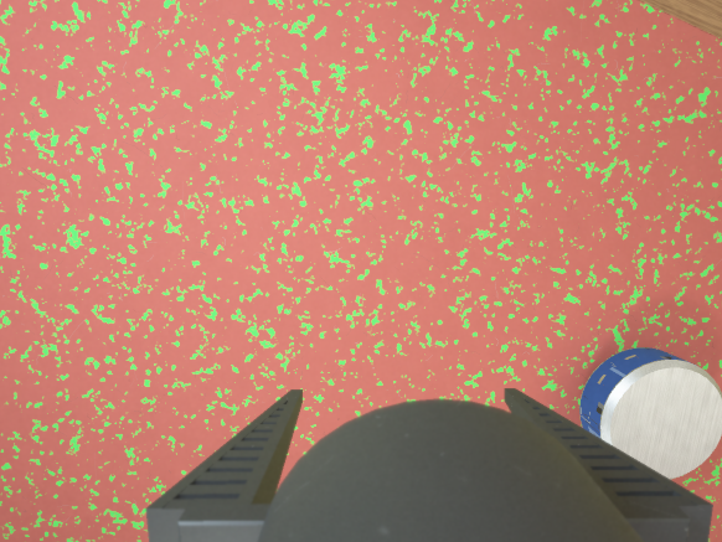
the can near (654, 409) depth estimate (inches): 10.9
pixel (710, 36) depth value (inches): 11.1
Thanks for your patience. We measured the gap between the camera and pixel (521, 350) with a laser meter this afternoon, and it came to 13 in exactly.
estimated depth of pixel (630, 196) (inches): 12.5
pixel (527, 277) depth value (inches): 12.7
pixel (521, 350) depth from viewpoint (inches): 13
